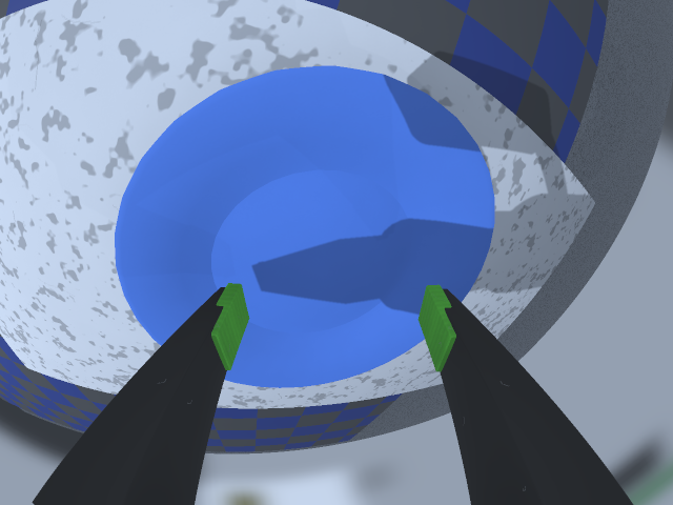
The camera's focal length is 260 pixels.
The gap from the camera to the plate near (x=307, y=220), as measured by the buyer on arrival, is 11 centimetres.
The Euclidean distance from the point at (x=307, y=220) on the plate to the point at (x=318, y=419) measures 28.4 centimetres.
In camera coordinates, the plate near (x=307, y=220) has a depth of 11 centimetres.
